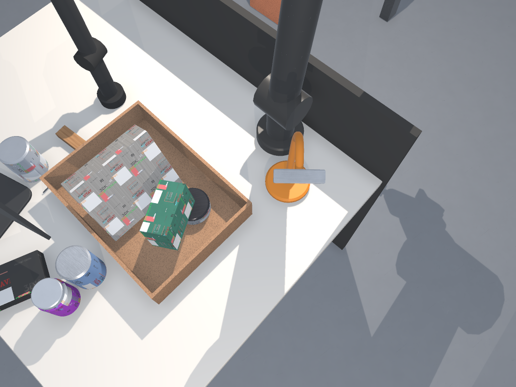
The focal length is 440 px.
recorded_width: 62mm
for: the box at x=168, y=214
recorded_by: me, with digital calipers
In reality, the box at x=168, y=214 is 62mm wide.
